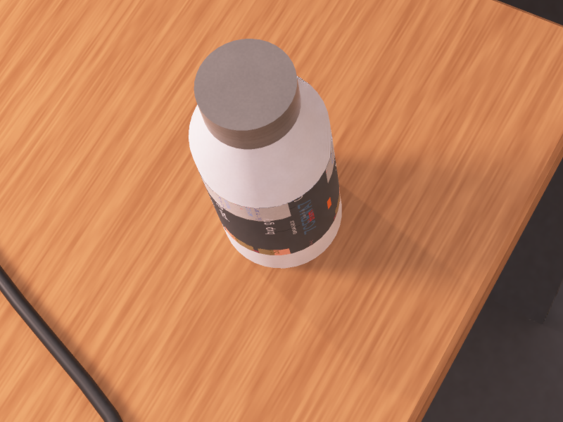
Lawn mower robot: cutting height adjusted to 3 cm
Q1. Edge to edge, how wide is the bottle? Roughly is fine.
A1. approximately 4 cm

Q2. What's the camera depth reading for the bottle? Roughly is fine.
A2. approximately 31 cm

